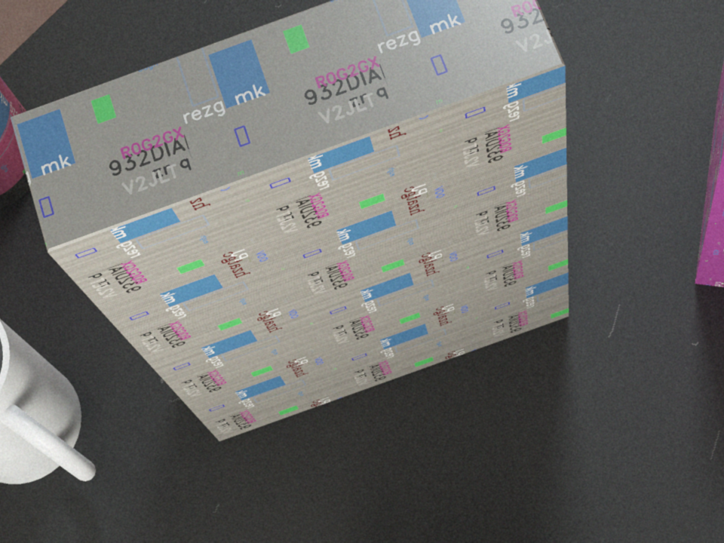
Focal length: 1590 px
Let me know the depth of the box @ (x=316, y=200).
57.4 cm.
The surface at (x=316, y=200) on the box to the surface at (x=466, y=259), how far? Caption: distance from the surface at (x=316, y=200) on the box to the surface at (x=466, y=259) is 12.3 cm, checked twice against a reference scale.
12.3 cm.
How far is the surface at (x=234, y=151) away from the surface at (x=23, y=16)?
88.6 cm.
